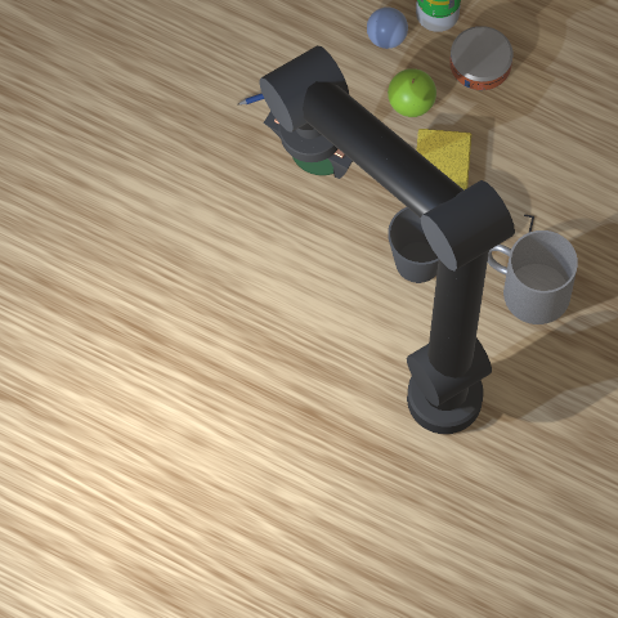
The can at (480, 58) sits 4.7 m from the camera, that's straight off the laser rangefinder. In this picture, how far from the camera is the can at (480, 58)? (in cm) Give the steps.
Depth = 470.0 cm (from the question)
So the depth is 470.0 cm.
